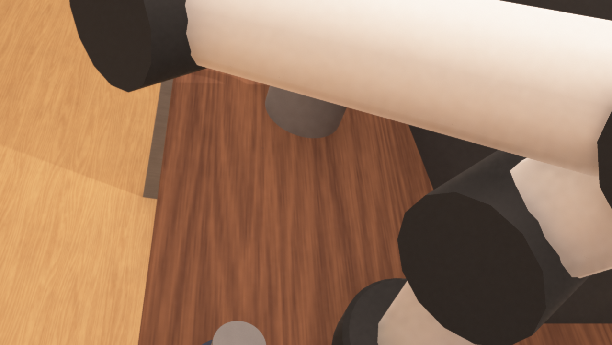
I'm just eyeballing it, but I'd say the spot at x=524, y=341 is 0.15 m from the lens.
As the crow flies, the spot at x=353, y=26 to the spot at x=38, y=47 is 1.54 m.
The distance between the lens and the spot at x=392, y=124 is 0.73 m.
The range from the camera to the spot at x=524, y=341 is 0.57 m.
